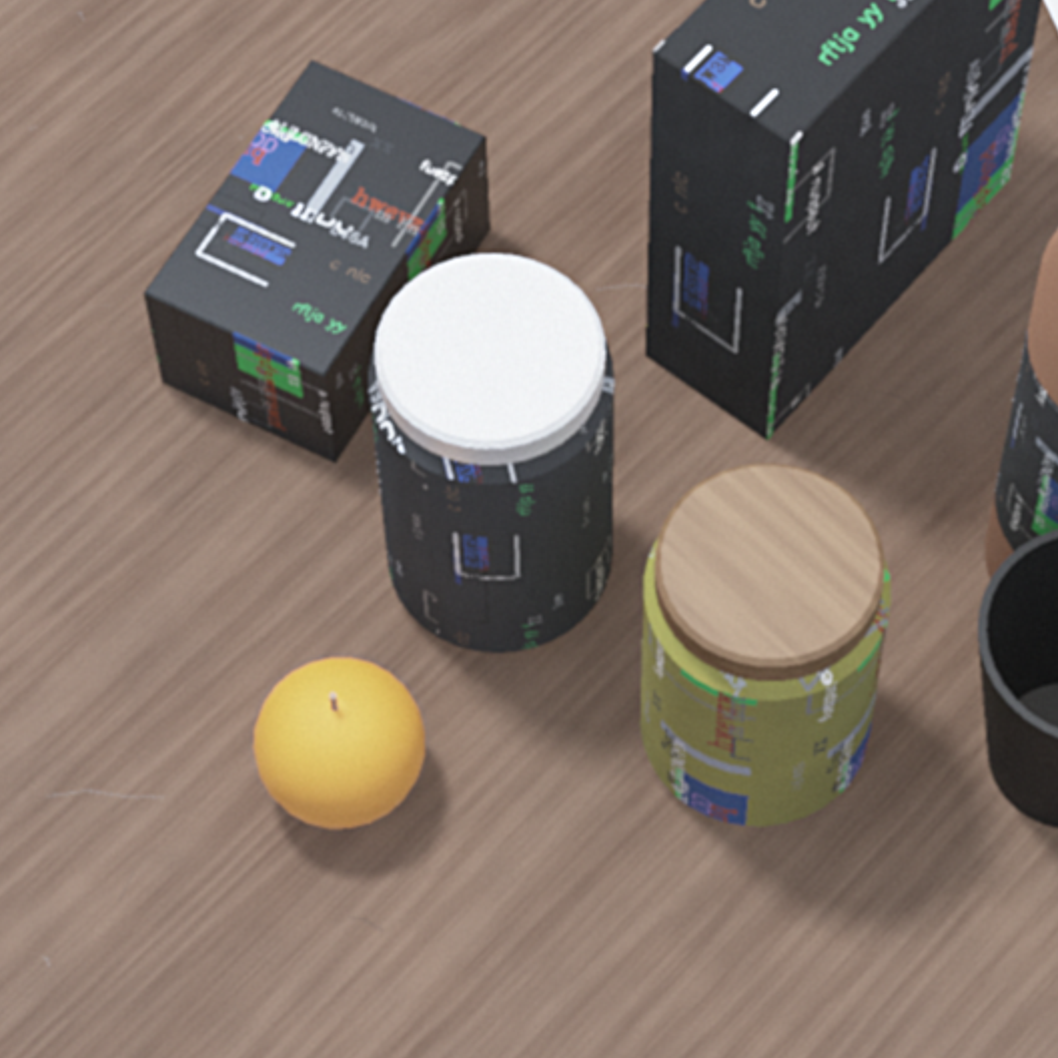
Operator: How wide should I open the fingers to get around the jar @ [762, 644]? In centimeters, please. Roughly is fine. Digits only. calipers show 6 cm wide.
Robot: 6
